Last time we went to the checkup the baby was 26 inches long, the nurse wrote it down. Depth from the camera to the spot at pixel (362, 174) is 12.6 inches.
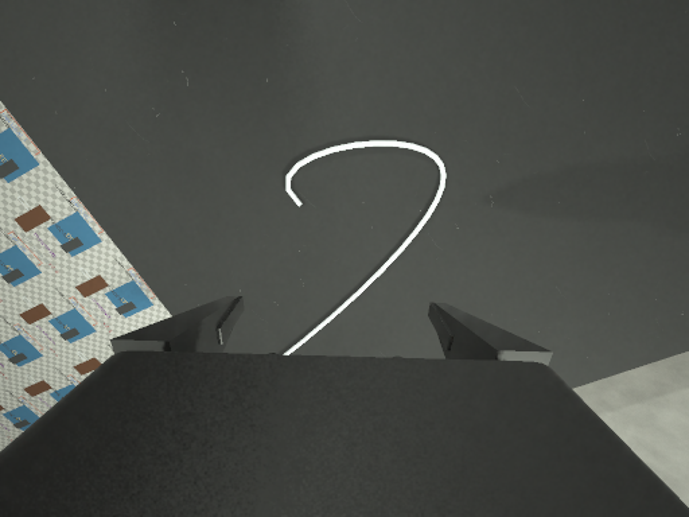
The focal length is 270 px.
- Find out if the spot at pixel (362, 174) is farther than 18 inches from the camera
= No
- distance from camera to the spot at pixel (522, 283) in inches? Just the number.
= 14.7
